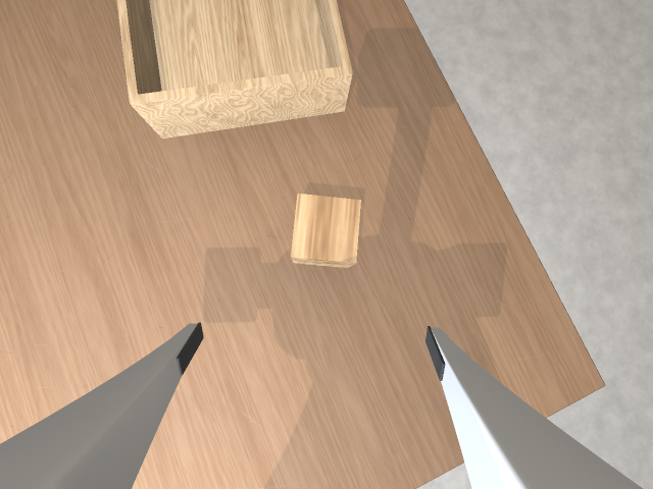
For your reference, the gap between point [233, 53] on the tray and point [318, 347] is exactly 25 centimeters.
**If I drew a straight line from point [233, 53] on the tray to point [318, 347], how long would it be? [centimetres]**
The answer is 25 centimeters.

